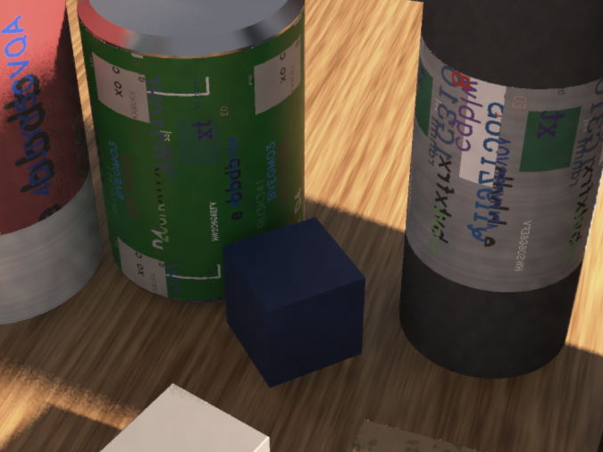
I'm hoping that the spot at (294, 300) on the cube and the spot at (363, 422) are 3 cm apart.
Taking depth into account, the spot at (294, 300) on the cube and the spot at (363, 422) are 5 cm apart.
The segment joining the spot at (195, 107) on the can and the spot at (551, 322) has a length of 14 cm.
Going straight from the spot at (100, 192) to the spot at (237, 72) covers 13 cm.
